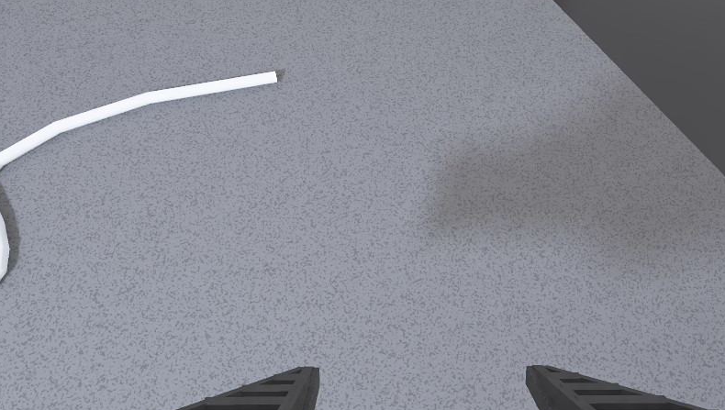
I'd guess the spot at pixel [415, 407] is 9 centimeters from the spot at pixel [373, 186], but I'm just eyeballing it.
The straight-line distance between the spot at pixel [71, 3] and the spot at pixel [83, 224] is 17 centimeters.
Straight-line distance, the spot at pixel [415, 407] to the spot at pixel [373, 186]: 11 centimeters.
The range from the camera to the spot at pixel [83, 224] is 24 centimeters.
